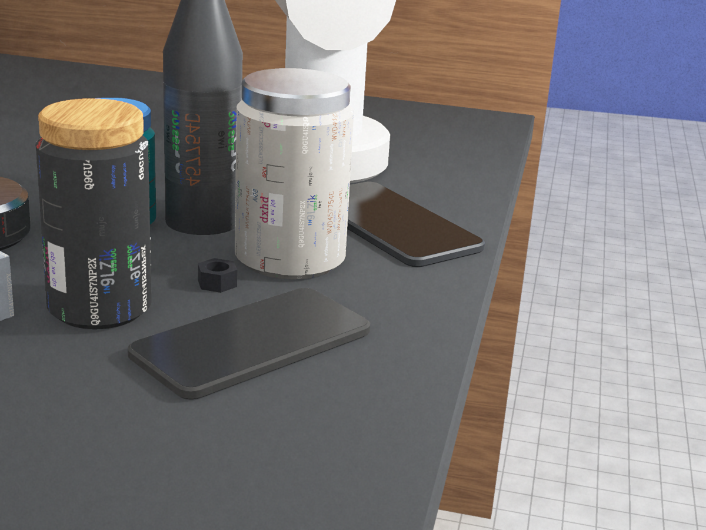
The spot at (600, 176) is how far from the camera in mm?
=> 2899
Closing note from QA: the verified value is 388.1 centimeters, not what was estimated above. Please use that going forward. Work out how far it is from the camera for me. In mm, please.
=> 3881
